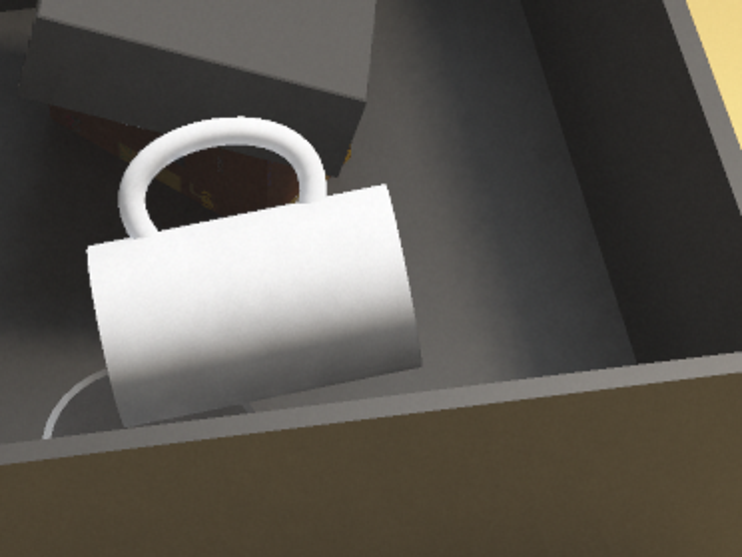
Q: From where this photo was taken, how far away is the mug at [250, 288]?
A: 1.016 metres.
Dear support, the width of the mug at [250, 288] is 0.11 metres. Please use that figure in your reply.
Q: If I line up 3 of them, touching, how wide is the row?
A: 0.33 metres.
